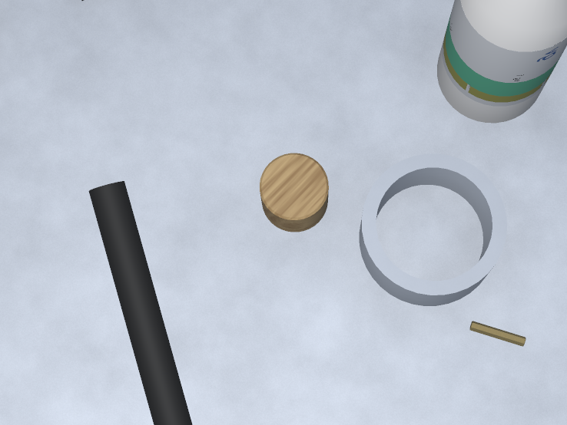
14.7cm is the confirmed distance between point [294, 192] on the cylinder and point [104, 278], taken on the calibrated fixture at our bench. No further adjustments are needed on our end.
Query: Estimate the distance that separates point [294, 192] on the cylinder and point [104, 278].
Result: 14.7cm
